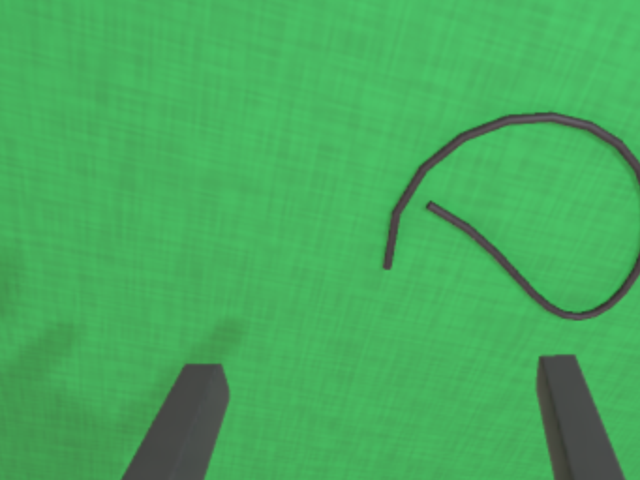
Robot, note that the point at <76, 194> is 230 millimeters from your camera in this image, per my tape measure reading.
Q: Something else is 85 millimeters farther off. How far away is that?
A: 315 millimeters.
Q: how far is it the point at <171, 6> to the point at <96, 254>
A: Approx. 107 millimeters.
